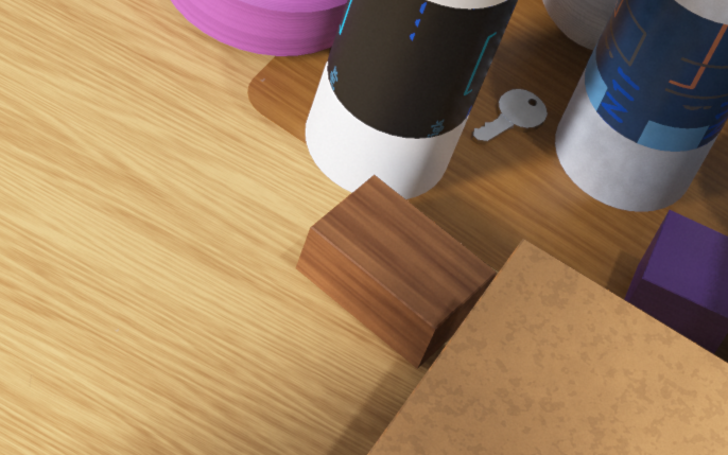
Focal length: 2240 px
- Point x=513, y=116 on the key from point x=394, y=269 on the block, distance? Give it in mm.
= 124
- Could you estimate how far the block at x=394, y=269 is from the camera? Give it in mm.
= 838
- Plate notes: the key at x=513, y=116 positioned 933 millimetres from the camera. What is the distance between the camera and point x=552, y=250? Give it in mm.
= 898
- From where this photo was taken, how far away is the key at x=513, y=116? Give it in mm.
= 933
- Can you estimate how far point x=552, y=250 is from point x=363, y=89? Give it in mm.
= 109
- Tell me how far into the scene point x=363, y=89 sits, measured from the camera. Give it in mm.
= 850
